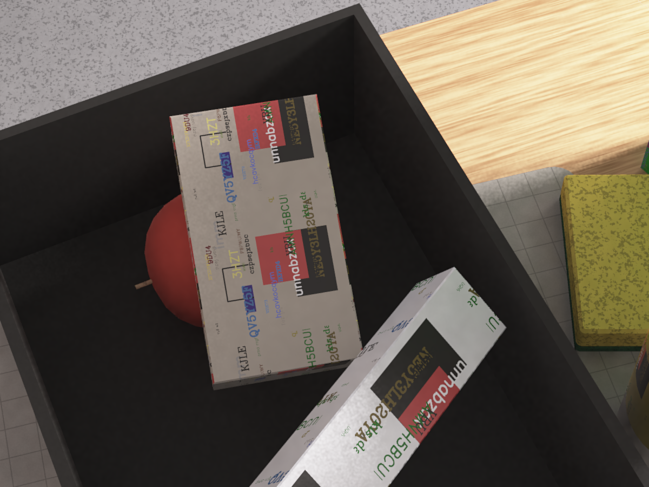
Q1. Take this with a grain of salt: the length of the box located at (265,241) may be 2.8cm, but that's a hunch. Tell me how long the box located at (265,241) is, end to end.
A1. Approx. 14.4cm.

